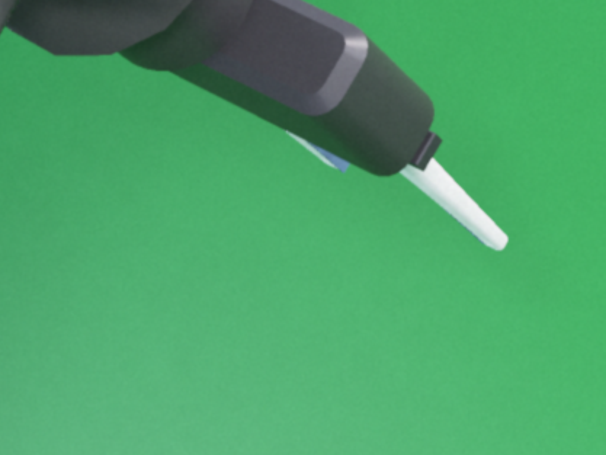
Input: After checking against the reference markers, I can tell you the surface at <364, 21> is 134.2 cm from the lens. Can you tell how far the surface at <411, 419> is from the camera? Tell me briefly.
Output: It's 119 cm away.
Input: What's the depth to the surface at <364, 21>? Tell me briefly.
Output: That's given as 134.2 cm.
